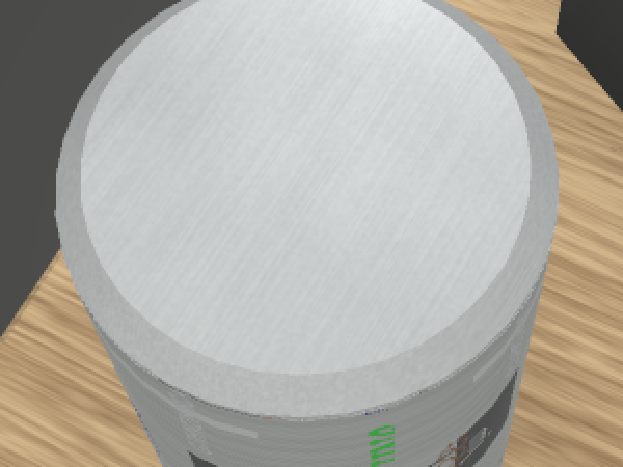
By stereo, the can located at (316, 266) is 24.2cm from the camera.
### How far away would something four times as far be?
96.8cm.

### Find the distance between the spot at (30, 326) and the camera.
41.1cm.

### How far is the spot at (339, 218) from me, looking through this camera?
24.5cm.

